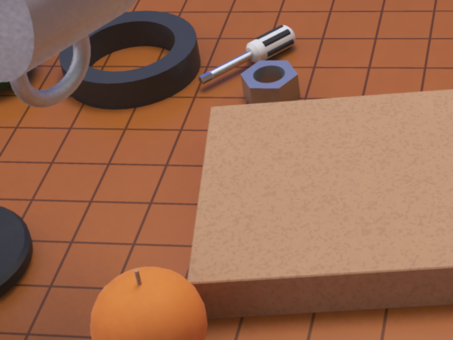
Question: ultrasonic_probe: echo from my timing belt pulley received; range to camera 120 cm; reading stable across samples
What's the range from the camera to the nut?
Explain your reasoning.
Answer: Real size: about 4.3 cm
Endpoints: (242, 83), (298, 79)
Apparent size = sqrt((298 - 242)^2 + (83 - 79)^2) = 56 px
Focal length: about 1240 px
Depth = focal length * real size / apparent size = 1240 * 4.3 / 56 = 95.2 cm
